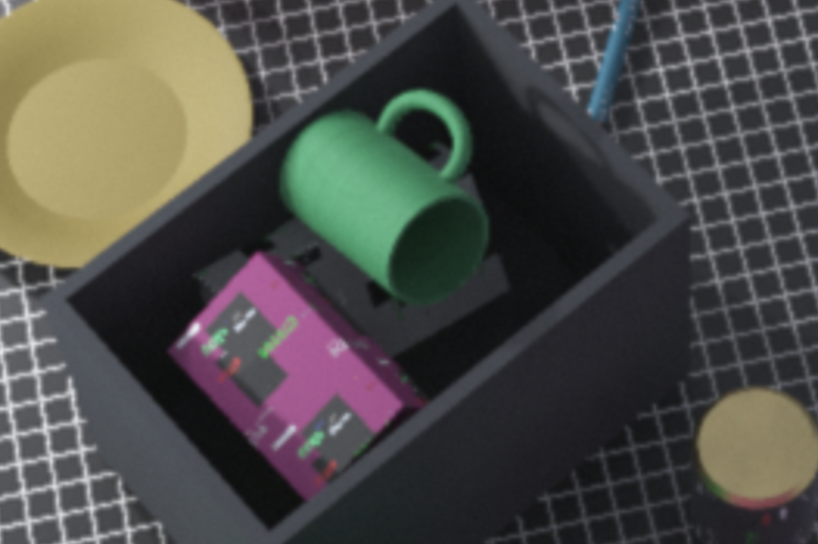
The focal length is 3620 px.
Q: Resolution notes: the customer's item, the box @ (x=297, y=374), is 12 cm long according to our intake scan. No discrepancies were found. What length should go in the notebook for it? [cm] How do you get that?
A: True size = 12.0 cm (given)
No estimate is needed, so the answer is 12.0 cm.
